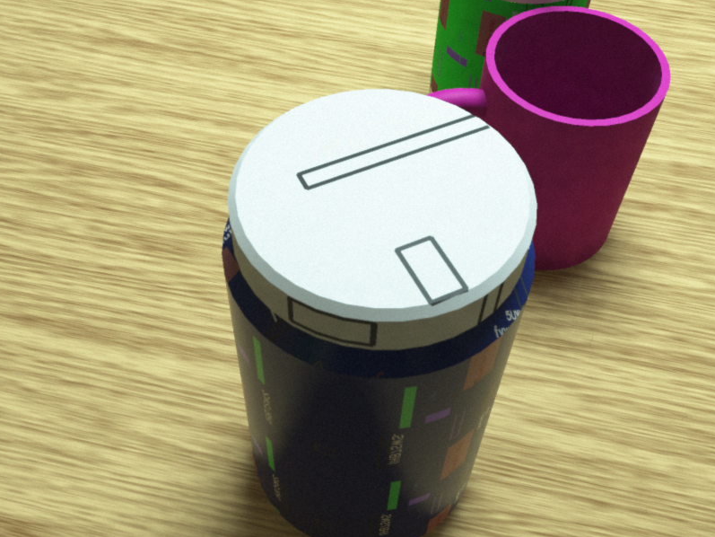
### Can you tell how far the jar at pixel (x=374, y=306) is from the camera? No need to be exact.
0.18m

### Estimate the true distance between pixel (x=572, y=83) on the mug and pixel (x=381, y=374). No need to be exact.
0.21m

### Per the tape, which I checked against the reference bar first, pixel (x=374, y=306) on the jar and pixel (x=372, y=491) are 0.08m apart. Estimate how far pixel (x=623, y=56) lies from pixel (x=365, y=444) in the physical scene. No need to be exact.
0.19m

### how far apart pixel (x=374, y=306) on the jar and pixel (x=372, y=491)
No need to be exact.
0.08m

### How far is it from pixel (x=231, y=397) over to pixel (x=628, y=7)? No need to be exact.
0.29m

